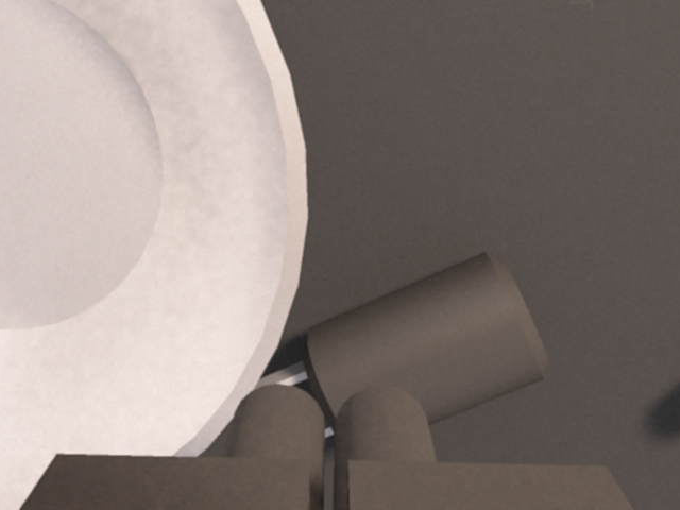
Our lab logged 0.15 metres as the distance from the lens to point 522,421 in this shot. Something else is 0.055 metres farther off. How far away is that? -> 0.205 metres.
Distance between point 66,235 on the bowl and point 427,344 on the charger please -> ~0.064 metres.
